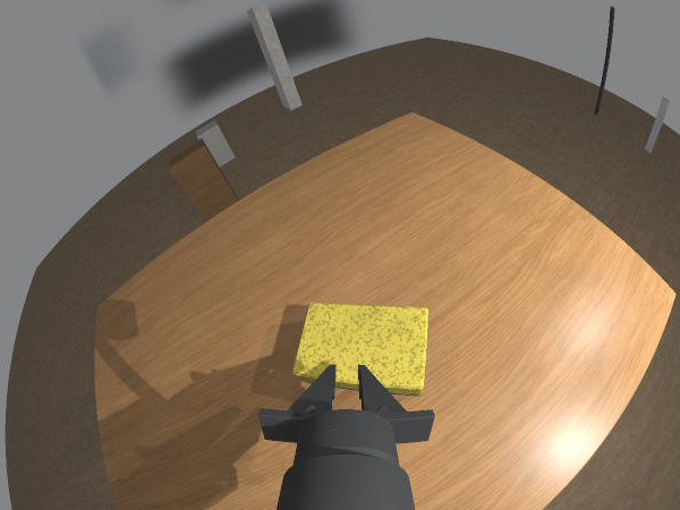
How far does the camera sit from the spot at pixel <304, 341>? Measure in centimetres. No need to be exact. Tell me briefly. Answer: 23 cm from the camera.
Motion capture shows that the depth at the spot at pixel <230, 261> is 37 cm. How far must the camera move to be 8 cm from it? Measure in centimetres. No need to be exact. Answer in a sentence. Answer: That would be 29 cm.
